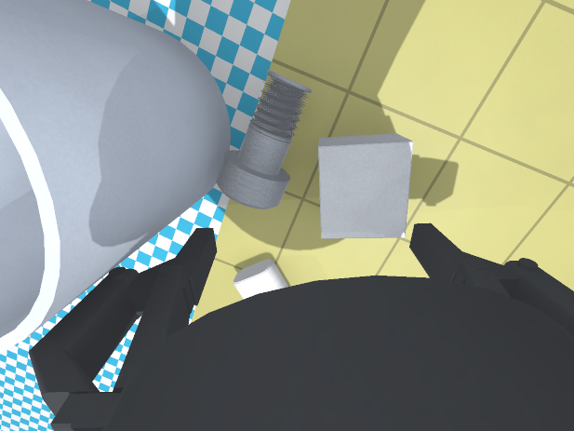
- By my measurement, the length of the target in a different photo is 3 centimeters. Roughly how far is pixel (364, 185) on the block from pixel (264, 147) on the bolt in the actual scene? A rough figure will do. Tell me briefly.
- 4 centimeters
